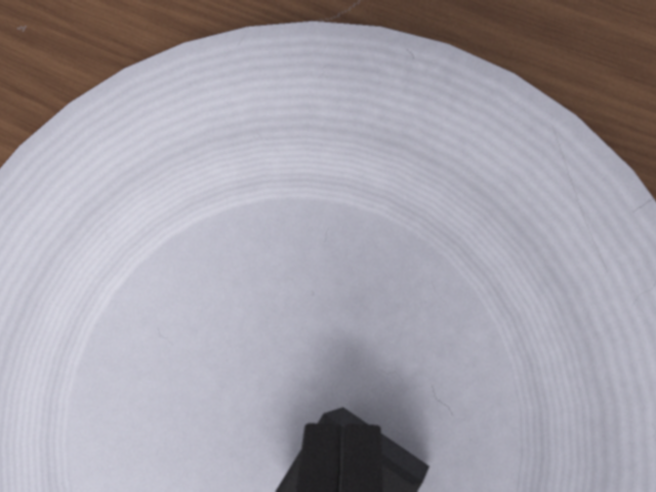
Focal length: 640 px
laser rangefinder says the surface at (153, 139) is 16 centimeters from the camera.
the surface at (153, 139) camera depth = 16 centimeters
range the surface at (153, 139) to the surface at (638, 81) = 12 centimeters
